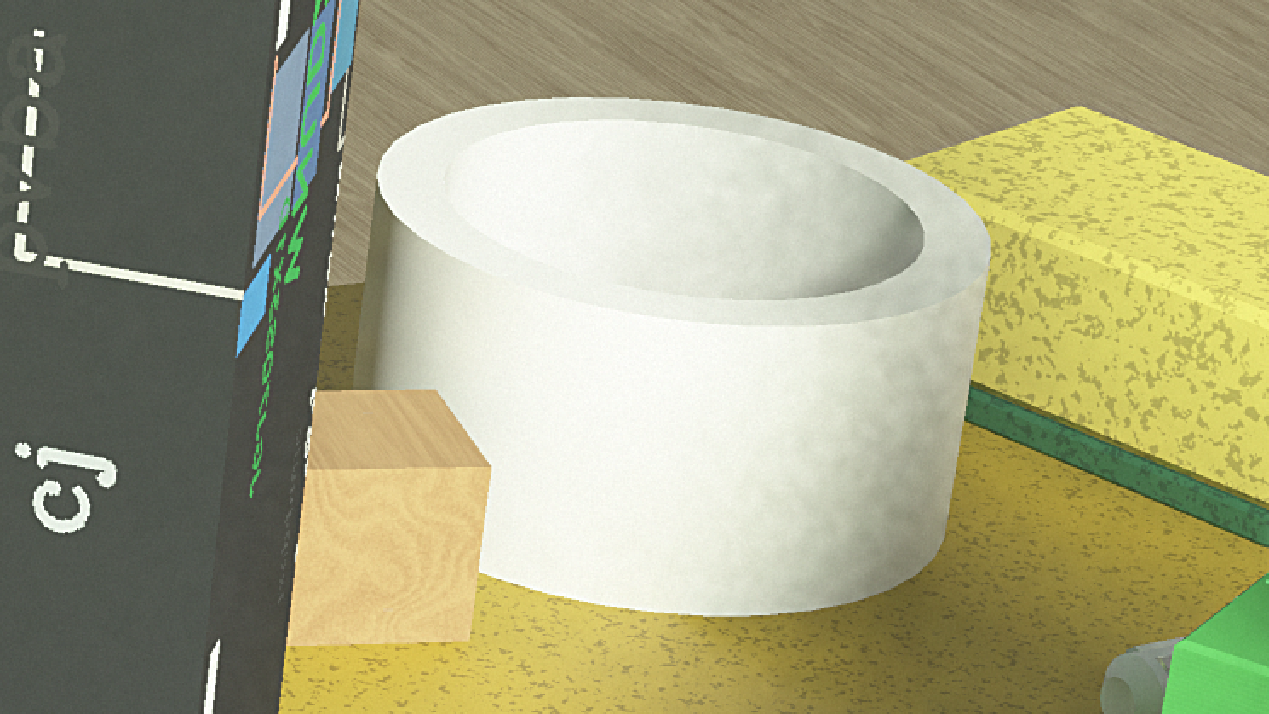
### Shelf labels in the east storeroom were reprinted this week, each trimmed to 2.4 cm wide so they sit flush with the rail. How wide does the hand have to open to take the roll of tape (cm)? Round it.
9 cm

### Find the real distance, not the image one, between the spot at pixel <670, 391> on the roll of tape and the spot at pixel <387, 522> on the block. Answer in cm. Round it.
5 cm

